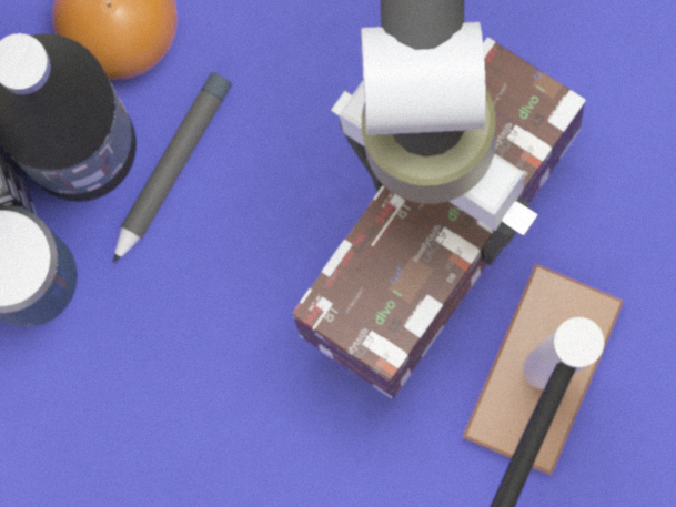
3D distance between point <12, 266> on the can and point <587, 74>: 1.3 feet.
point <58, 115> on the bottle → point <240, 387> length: 0.9 feet.
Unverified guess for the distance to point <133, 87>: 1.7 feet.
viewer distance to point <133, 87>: 5.4 feet.
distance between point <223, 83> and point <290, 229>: 0.3 feet.
